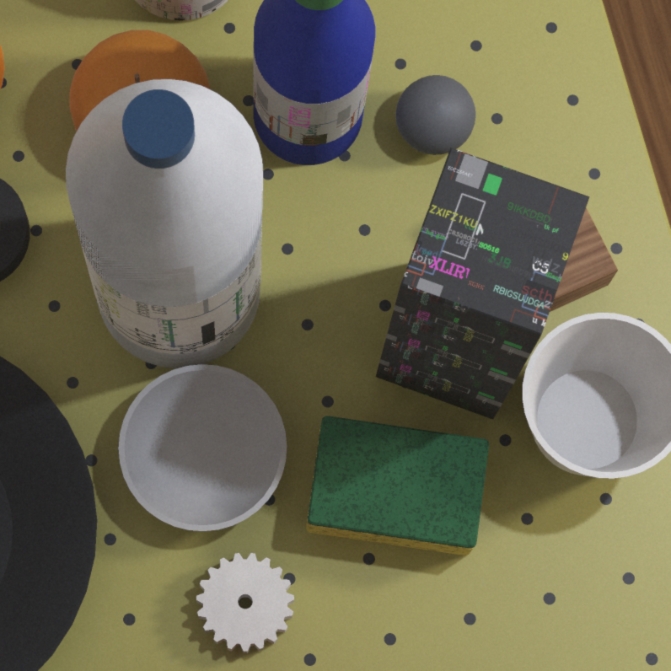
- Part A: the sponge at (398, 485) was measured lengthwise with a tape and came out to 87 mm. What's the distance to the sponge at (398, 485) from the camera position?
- roughly 1277 mm
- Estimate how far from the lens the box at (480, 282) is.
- roughly 1111 mm
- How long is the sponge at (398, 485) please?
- 87 mm
